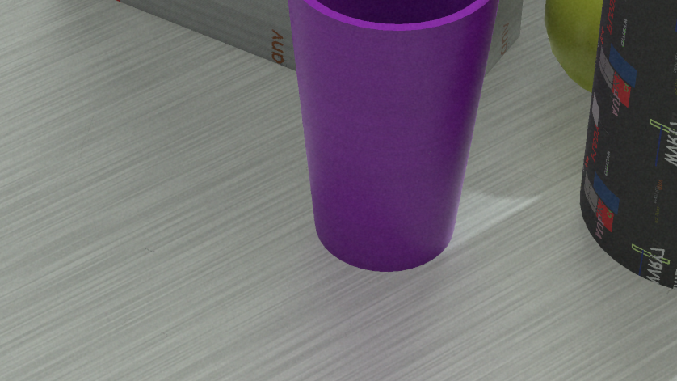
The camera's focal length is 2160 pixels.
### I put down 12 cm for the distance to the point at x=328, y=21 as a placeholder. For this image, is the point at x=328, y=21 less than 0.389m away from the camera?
No.

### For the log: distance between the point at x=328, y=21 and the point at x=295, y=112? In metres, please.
0.132

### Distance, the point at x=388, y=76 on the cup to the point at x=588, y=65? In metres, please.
0.122

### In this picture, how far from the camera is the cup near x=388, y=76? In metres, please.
0.625

